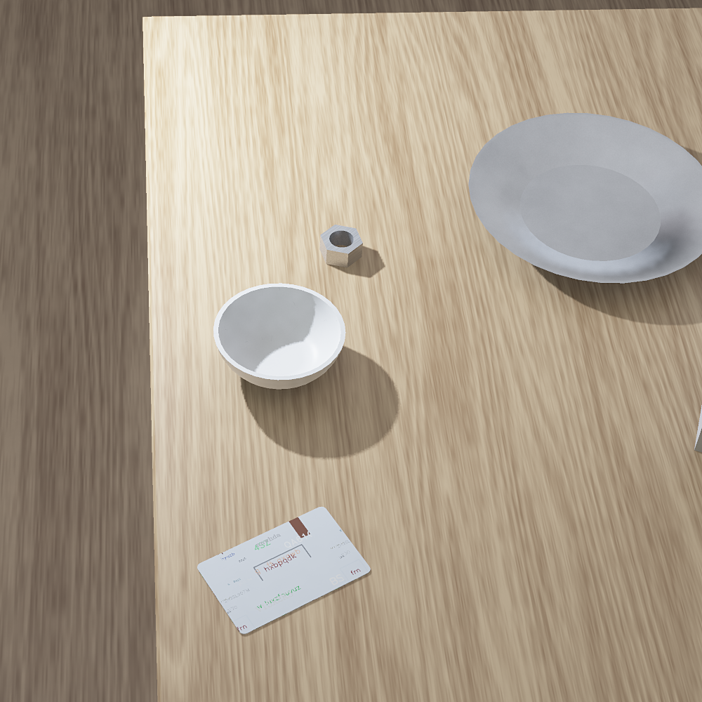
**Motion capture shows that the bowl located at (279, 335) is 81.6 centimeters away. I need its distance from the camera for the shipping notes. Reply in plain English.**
The distance from the camera to the bowl located at (279, 335) is 81.6 centimeters.

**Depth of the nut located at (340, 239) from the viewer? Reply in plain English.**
The nut located at (340, 239) sits 86.5 centimeters from the camera.

